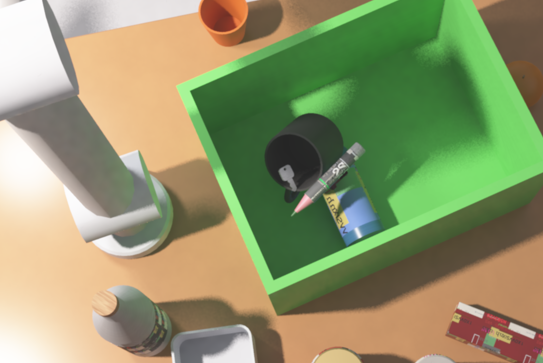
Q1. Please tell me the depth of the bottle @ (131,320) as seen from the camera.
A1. 1.45 metres

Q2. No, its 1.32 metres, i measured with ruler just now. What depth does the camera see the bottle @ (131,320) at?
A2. 1.32 metres

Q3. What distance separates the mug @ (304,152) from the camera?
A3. 1.5 metres

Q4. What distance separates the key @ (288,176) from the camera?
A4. 1.44 metres

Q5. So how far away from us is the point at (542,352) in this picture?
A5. 1.45 metres

